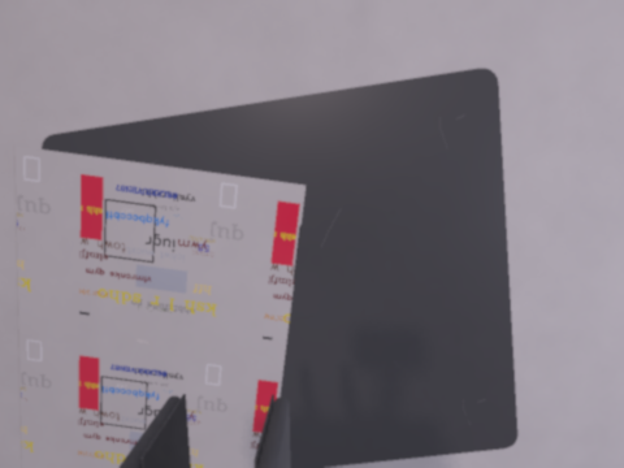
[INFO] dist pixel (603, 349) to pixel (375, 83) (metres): 0.263
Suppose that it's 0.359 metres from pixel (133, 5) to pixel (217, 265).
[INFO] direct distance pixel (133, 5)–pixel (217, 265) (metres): 0.359
